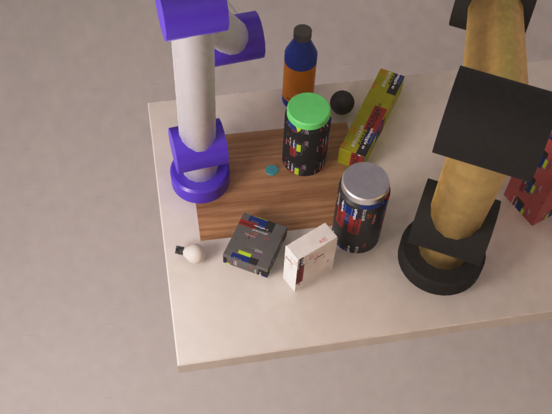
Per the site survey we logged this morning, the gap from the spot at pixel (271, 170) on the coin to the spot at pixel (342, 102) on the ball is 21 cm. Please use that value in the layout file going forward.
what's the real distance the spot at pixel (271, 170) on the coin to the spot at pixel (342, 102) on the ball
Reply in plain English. 21 cm
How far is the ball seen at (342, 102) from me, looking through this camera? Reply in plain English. That's 175.3 cm.
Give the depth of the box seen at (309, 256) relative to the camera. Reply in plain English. Depth: 147.3 cm.
